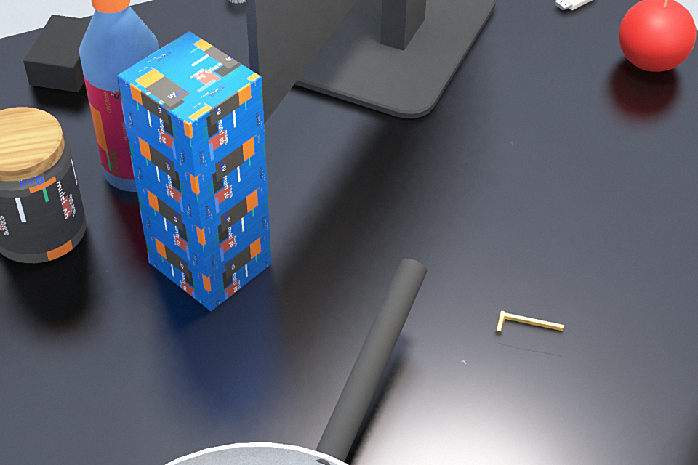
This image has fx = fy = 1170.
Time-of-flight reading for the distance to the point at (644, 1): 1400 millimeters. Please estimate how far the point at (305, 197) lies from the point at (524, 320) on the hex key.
About 281 millimeters
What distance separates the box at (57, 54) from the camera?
About 1377 millimeters
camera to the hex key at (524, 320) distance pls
About 1165 millimeters
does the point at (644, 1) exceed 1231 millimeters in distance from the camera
Yep
